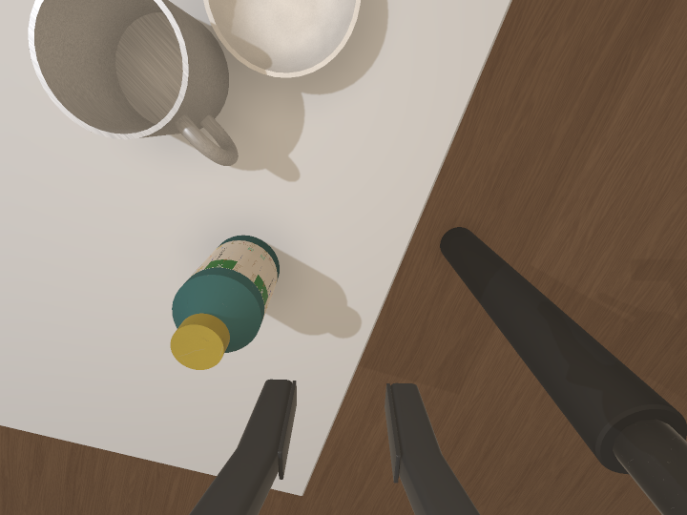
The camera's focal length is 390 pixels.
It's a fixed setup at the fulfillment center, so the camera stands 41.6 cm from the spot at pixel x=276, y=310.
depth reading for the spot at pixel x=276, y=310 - 41.6 cm
